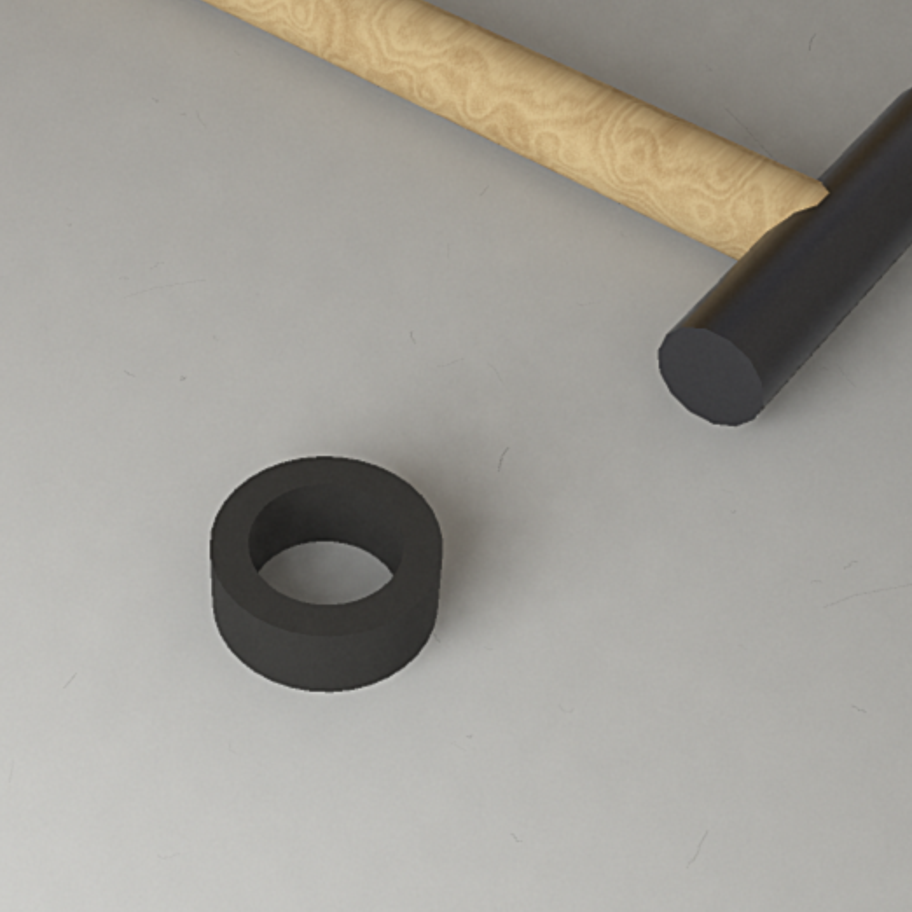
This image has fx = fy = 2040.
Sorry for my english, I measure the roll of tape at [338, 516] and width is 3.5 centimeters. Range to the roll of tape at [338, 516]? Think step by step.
Physical size = 3.5 cm (from the question)
Endpoints: (212, 573), (441, 573)
Apparent size = 441 - 212 = 229 px
Depth = focal length * physical size / apparent size = 2040 * 3.5 / 229 = 31.2 cm
